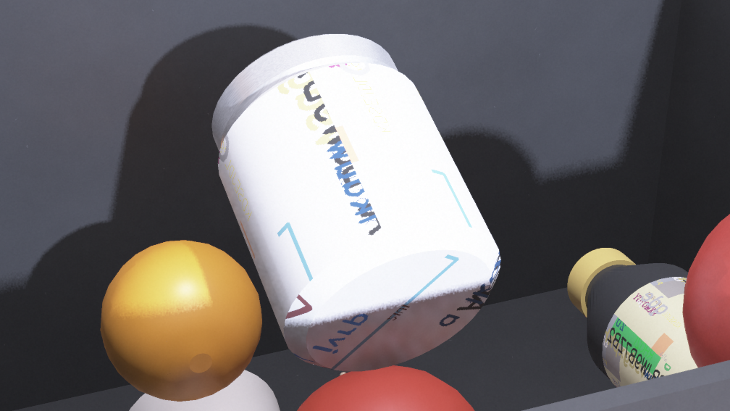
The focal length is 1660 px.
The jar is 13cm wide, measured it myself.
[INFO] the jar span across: 13cm
